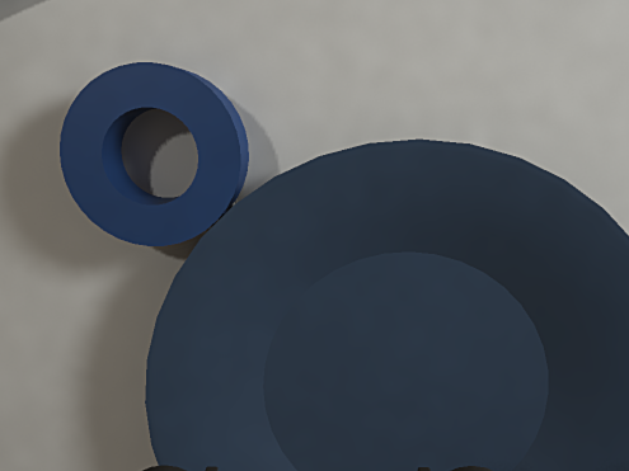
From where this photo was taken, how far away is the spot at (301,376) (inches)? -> 9.1 inches.
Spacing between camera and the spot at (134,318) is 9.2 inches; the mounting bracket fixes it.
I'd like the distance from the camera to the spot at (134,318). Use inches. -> 9.2 inches.
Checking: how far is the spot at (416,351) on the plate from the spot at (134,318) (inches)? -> 4.2 inches.
